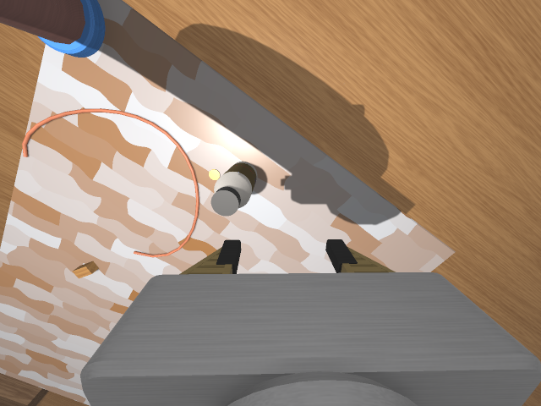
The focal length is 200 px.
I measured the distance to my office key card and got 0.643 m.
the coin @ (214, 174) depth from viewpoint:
0.339 m
